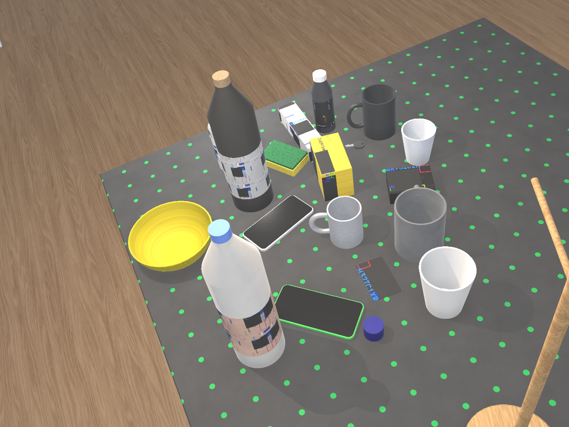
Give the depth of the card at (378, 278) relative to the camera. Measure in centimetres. 105.4
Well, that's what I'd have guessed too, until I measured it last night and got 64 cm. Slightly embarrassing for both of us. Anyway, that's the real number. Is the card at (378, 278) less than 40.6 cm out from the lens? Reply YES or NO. NO
